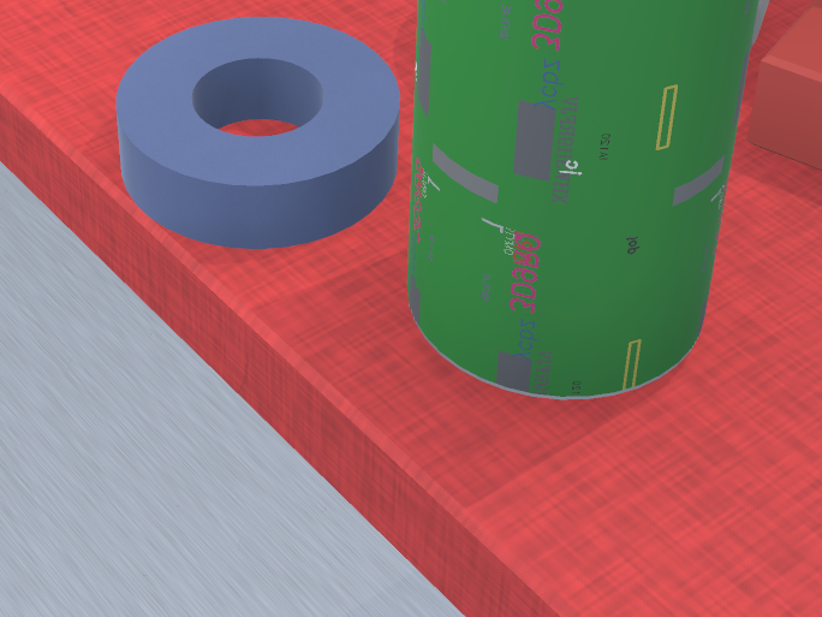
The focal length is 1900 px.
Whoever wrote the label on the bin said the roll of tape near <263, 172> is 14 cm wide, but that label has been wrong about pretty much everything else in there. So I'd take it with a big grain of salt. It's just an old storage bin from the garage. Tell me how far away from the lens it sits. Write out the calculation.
True size ≈ 6.6 cm
Opposite edges: (118, 132), (398, 132)
Size in pixels = 398 − 118 = 280 px
Depth = focal length × true size / size in pixels = 1900 × 6.6 / 280 = 44.8 cm
